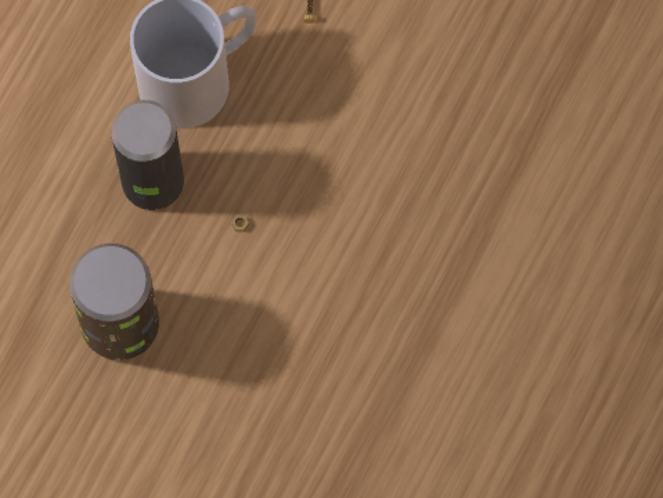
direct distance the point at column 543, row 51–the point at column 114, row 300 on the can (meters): 0.5
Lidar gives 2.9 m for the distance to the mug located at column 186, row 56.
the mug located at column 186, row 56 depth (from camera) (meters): 2.9
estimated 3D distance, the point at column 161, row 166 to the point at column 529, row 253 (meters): 0.3
